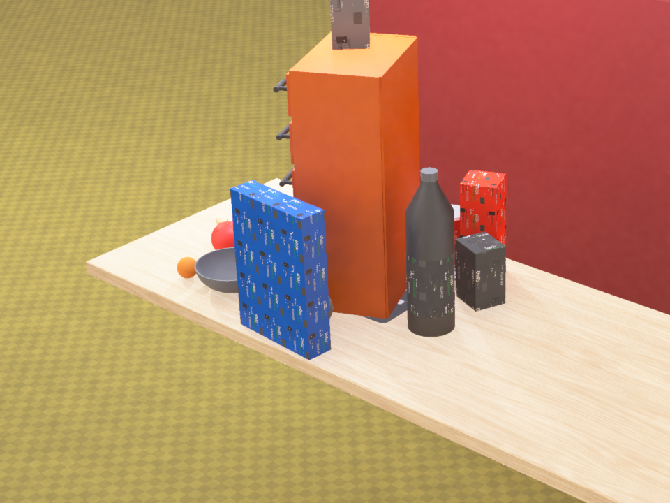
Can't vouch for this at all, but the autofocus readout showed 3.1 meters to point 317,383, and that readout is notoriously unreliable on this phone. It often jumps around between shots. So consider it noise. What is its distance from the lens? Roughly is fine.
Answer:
3.9 meters.
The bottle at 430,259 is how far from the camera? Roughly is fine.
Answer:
2.6 meters.
